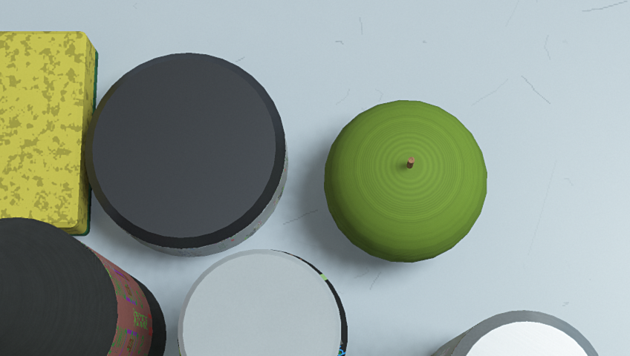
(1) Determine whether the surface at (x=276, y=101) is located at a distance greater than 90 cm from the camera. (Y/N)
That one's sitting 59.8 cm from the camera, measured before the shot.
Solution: N
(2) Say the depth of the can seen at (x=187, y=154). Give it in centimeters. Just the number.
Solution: 55.2
